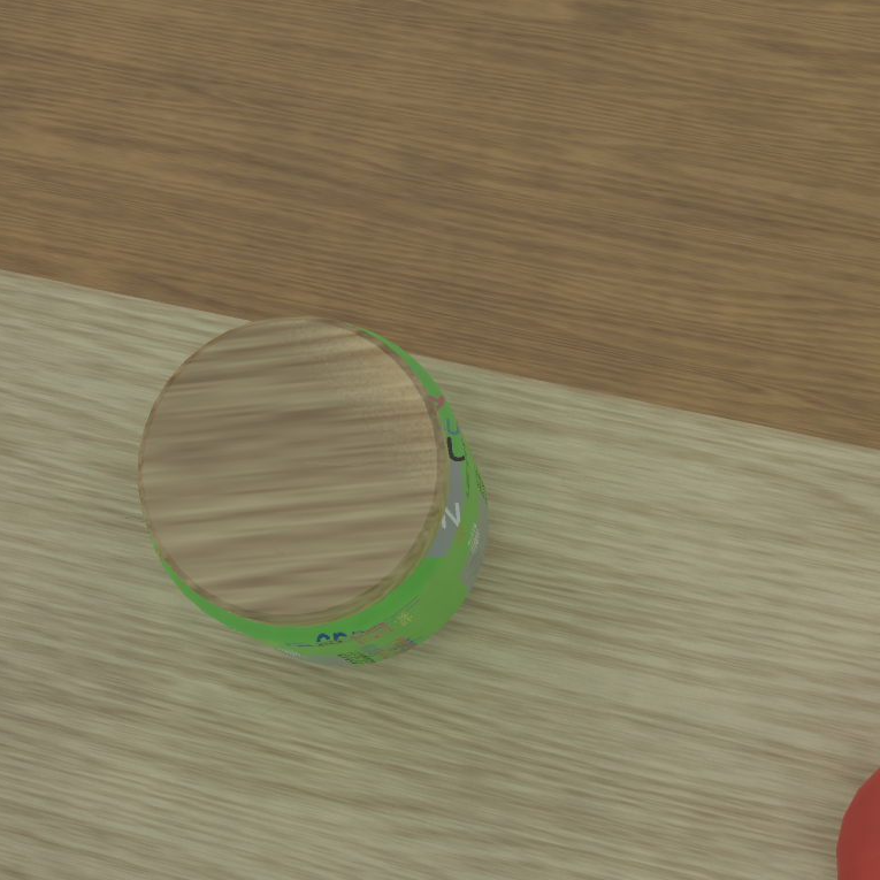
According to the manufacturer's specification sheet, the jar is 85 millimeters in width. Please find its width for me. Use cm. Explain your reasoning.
Physical size = 8.5 cm (given)
There's nothing to calculate: the width is 8.5 cm.
